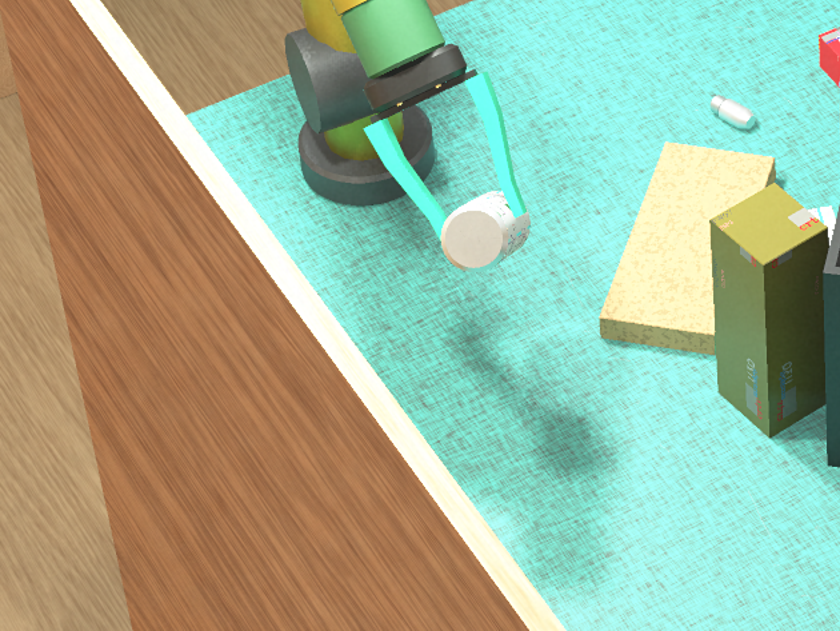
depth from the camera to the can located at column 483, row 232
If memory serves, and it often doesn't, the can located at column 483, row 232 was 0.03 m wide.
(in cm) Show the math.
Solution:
Physical size ≈ 6.1 cm
Edge pixels: (447, 257), (511, 212)
Size in the image = √((511 − 447)² + (257 − 212)²) = 78 px
Focal length ≈ 3660 px
Distance from the camera = focal length × physical size ÷ size in the image = 3660 × 6.1 ÷ 78 = 286.2 cm
